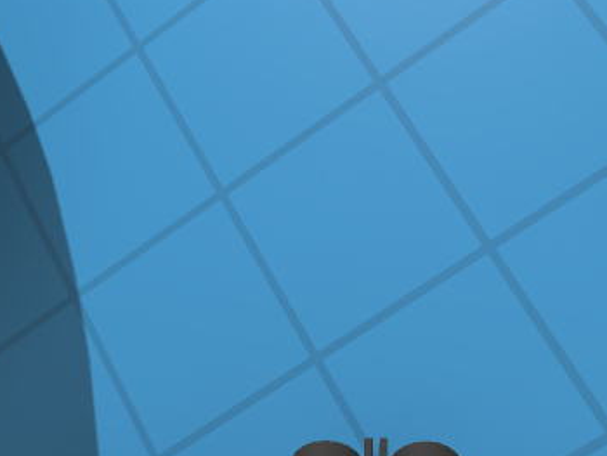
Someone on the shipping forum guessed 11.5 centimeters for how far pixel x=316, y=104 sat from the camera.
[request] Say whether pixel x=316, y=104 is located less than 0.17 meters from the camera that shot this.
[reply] Yes
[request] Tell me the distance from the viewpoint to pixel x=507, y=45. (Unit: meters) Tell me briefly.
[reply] 0.117 meters or so.
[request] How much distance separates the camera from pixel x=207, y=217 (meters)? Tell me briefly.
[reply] That's 0.13 meters.
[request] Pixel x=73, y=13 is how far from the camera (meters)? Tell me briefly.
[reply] Close to 0.146 meters.
